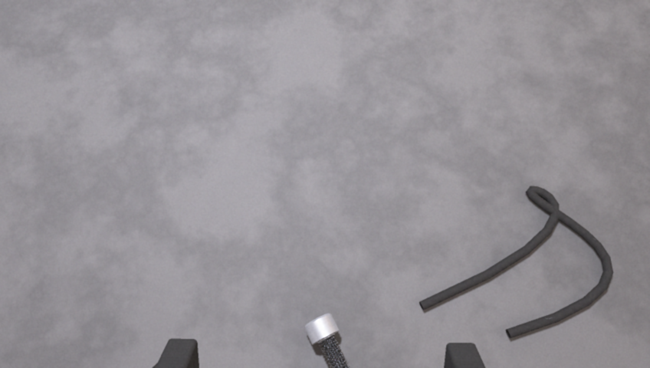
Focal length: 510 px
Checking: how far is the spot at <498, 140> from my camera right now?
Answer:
302 millimeters
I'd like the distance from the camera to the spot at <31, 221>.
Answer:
290 millimeters
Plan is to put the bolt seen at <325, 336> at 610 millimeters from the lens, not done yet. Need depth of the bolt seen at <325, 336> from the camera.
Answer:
253 millimeters
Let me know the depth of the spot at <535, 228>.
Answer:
283 millimeters
